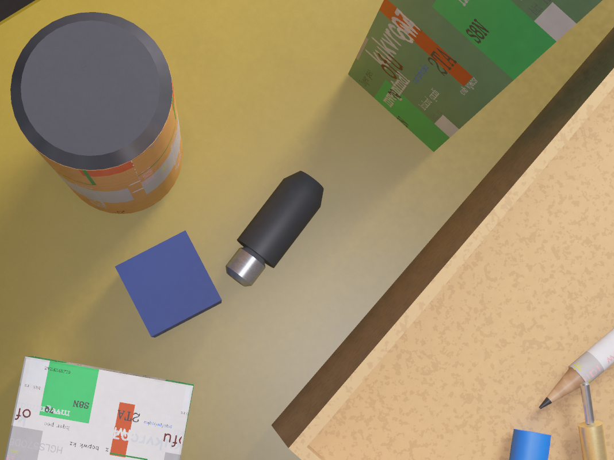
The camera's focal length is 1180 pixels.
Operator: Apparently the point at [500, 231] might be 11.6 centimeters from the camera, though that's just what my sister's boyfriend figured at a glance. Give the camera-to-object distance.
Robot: Around 52.2 centimeters
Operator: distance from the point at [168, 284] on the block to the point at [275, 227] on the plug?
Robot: Around 5.2 centimeters
